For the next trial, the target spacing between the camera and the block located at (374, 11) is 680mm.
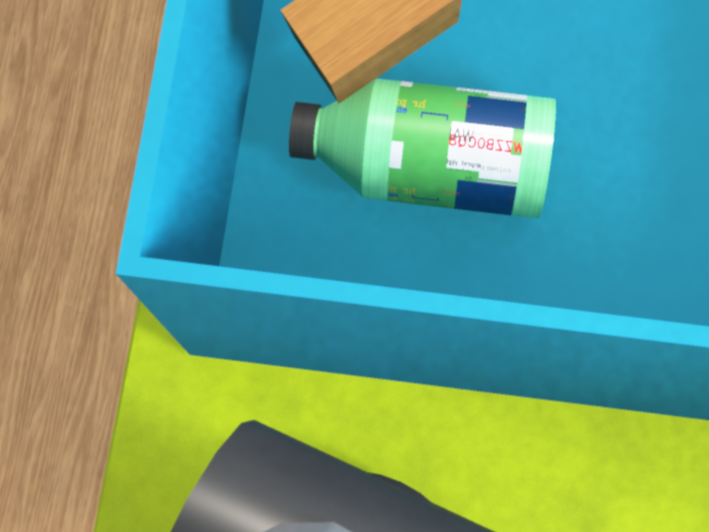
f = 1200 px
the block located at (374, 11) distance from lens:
573mm
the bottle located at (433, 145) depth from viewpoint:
612mm
